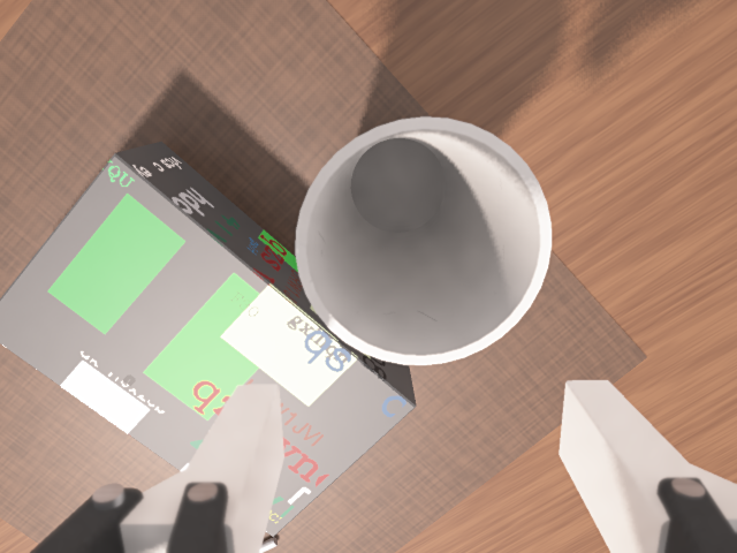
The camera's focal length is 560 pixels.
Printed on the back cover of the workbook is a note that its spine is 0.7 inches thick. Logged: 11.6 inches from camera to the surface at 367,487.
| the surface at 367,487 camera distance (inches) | 11.6 |
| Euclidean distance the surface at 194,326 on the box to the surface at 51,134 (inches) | 4.2 |
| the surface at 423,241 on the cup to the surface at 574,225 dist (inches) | 2.9 |
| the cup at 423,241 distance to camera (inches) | 9.1 |
